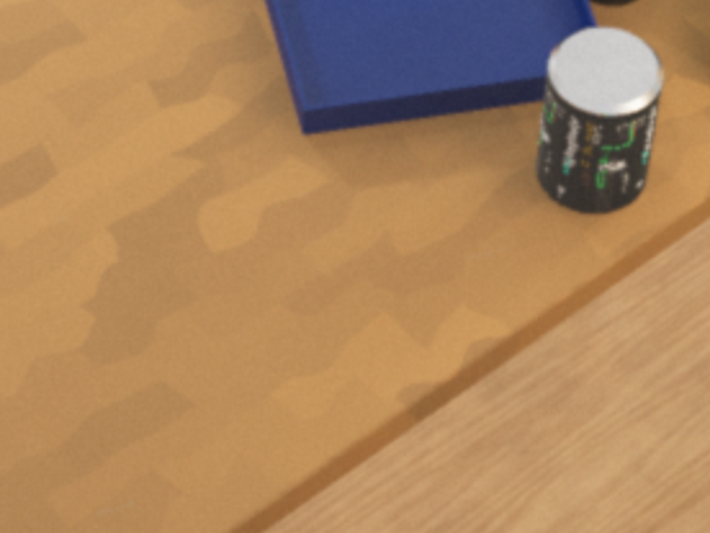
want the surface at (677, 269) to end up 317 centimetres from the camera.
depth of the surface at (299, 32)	253 centimetres
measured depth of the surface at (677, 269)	333 centimetres
